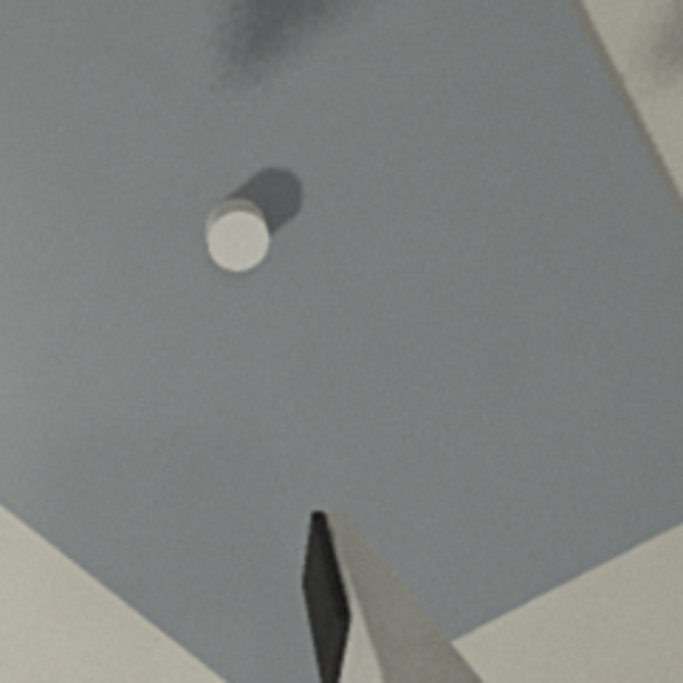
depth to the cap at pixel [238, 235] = 19.5 centimeters
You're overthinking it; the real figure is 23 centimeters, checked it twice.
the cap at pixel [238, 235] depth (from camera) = 23 centimeters
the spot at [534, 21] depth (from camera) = 23.5 centimeters
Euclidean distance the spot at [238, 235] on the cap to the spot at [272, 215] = 1.8 centimeters
